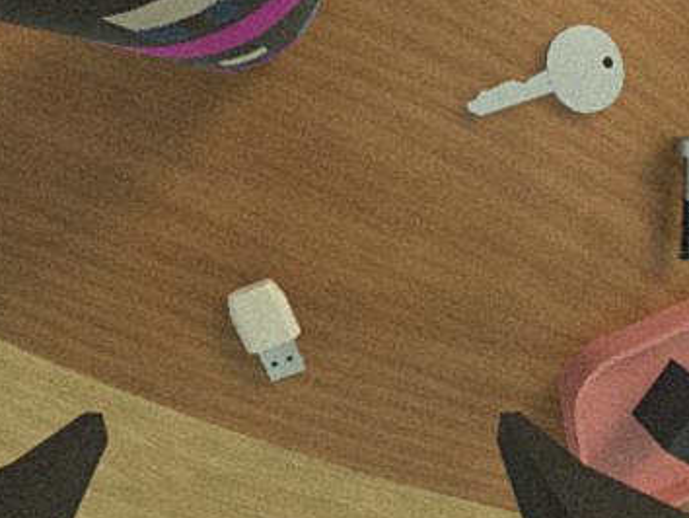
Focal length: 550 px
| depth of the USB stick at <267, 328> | 16.7 centimeters |
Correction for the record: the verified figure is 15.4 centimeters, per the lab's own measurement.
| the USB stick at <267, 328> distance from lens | 15.4 centimeters |
